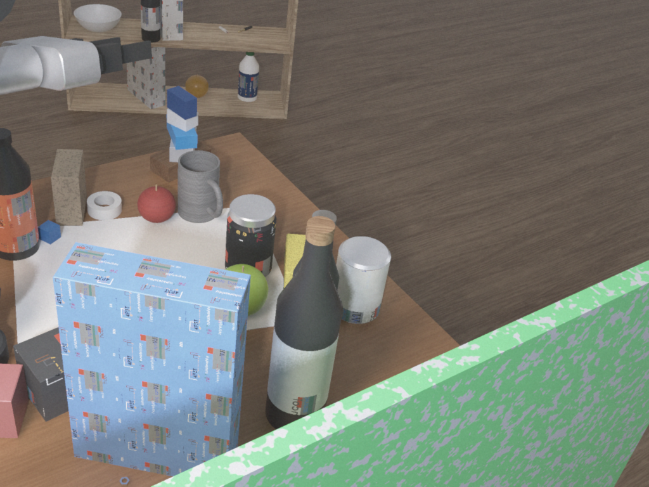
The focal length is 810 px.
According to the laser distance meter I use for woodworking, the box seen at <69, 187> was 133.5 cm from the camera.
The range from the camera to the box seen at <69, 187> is 133.5 cm.
